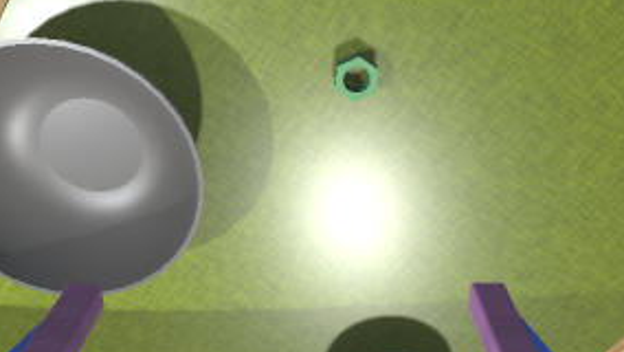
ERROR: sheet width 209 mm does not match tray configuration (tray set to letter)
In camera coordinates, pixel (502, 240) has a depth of 392 mm.
